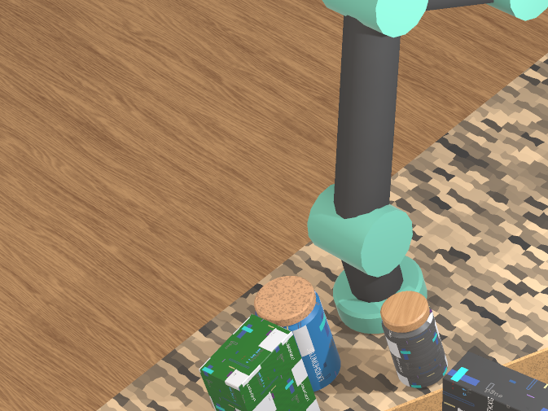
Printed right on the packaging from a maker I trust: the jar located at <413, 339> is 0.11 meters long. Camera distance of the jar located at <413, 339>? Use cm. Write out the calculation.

True span = 11.0 cm (from the question)
Endpoints: (399, 292), (427, 385)
Span in pixels = sqrt((427 - 399)^2 + (385 - 292)^2) = 97 px
Focal length ≈ 2500 px
Distance from the camera = focal length * true span / span in pixels = 2500 * 11.0 / 97 = 283.5 cm
